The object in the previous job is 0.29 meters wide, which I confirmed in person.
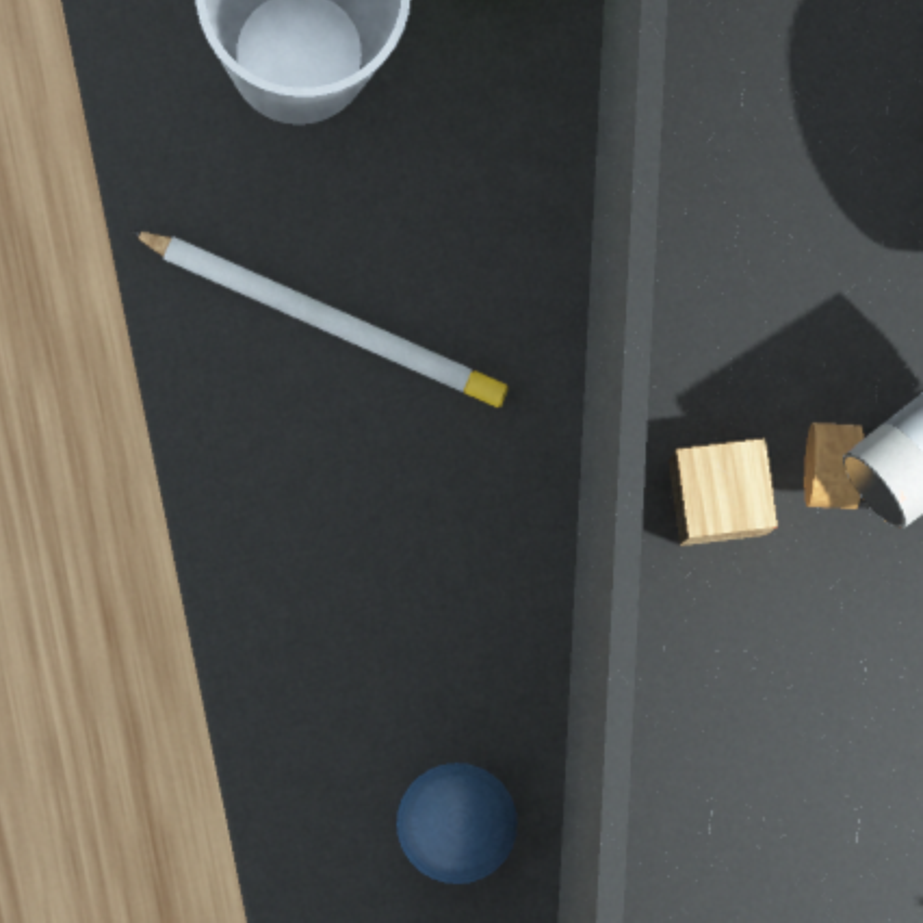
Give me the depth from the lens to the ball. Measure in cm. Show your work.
True size ≈ 4.2 cm
Opposite edges: (397, 823), (516, 823)
Apparent size = 516 − 397 = 119 px
Focal length ≈ 4330 px
Depth = focal length × true size ÷ apparent size = 4330 × 4.2 ÷ 119 = 152.8 cm
